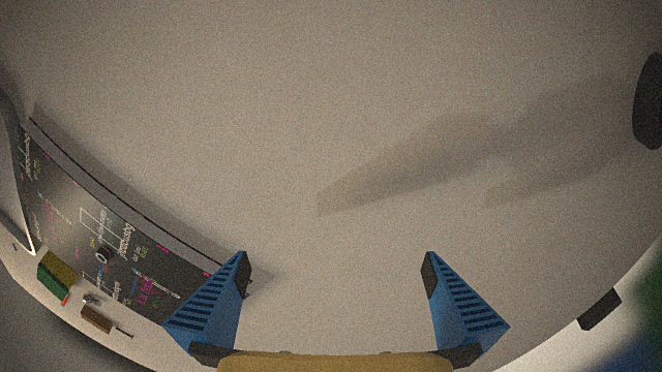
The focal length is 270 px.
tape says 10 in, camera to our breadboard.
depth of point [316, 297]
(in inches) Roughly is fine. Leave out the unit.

8

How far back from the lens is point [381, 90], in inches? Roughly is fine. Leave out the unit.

5

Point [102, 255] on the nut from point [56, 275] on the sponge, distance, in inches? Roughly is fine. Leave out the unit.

7

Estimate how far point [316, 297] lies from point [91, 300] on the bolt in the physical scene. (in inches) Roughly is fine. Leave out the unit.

13

